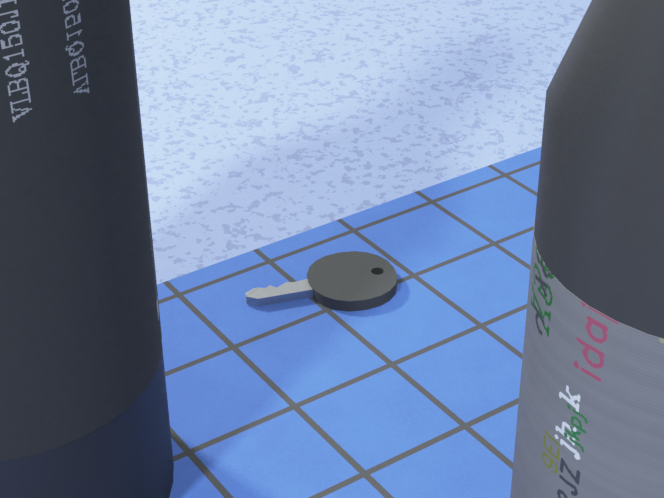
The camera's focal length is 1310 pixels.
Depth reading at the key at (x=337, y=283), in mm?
398 mm
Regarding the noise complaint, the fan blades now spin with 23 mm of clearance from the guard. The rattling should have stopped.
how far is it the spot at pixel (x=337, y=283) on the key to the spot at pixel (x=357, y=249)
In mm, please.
27 mm
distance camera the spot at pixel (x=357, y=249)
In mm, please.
422 mm
